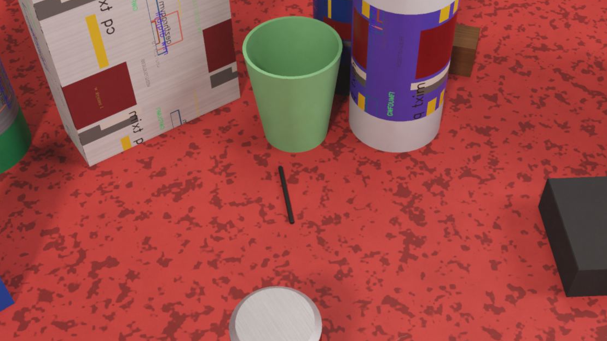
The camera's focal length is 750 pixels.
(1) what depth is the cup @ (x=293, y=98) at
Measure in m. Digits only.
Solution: 0.633
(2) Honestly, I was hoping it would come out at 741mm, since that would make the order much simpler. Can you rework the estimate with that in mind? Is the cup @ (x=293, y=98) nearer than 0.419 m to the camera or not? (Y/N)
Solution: N
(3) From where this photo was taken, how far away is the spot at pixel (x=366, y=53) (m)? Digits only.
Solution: 0.626
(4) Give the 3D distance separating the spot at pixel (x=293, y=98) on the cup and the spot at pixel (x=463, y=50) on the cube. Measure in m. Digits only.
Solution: 0.208
